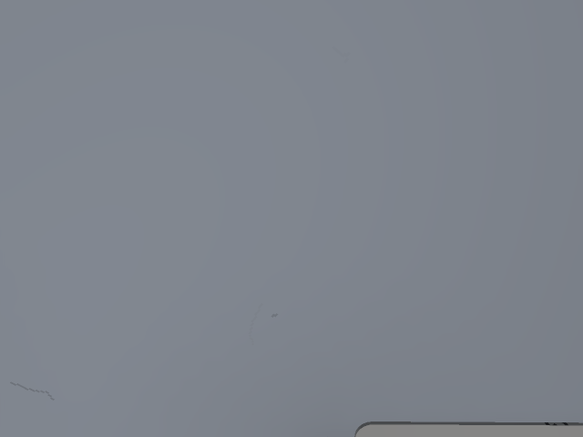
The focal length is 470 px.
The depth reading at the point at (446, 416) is 9.6cm.
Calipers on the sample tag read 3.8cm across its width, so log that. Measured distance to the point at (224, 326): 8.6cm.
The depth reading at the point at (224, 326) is 8.6cm.
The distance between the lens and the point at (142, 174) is 7.6cm.
